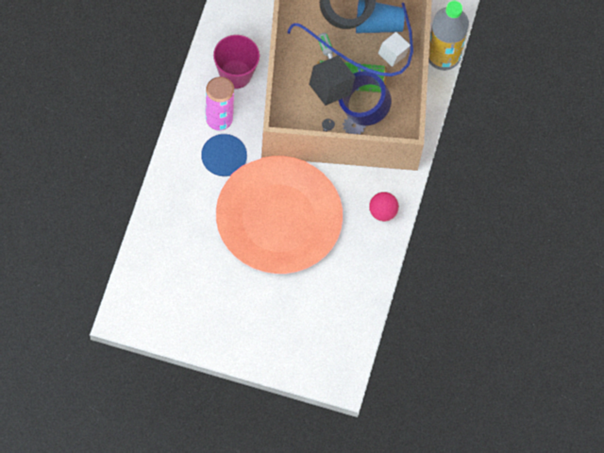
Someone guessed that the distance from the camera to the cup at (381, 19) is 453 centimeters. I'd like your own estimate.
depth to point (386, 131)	412 centimeters
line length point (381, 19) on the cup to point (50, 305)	114 centimeters
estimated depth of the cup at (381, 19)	415 centimeters
